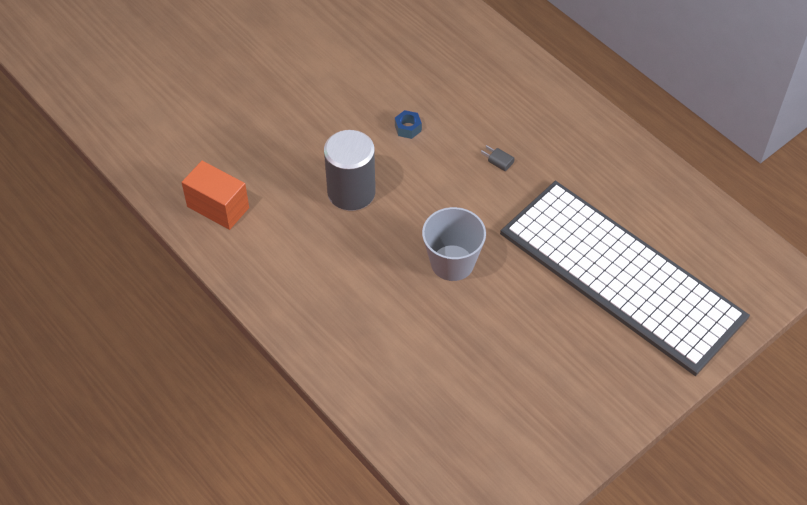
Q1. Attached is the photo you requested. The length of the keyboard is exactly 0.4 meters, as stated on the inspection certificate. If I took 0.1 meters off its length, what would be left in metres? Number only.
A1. 0.3

